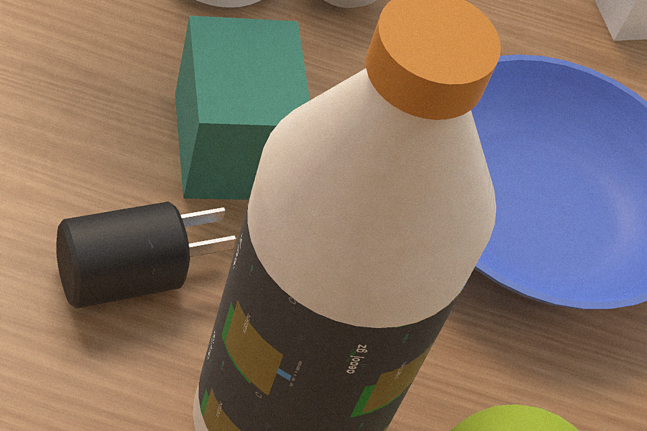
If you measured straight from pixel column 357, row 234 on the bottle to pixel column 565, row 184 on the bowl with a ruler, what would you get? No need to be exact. 24cm
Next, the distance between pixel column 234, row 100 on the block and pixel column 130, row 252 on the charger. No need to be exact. 7cm
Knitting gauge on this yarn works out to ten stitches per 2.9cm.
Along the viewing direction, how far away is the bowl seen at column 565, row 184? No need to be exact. 56cm
